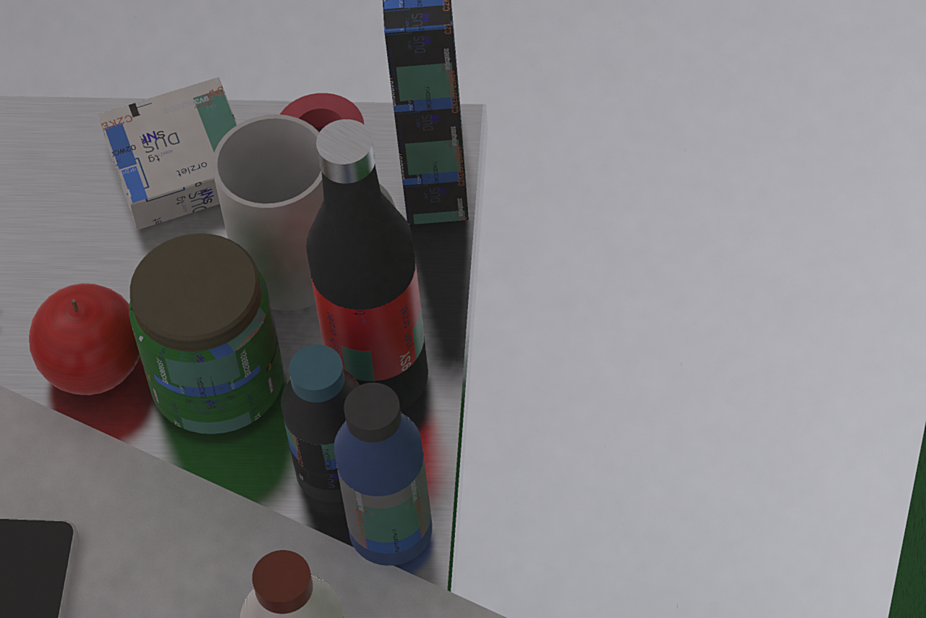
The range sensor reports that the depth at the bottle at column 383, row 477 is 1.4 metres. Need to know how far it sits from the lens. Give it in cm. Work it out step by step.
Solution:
Depth = 140.0 cm (as stated)
So the depth is 140.0 cm.
